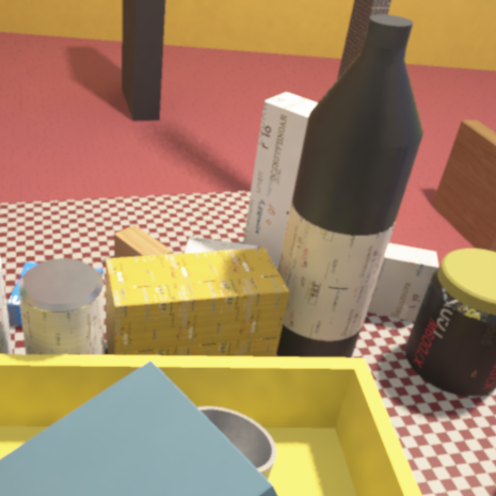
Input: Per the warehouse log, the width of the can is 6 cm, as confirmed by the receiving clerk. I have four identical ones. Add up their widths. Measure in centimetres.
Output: Going by the figure you gave, it's 24 cm.
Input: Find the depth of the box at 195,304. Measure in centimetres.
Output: 49 cm from the camera.
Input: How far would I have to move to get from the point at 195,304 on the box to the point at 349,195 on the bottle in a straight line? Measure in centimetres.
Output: Straight line: 14.4 cm.
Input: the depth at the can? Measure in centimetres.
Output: Depth: 43.9 cm.
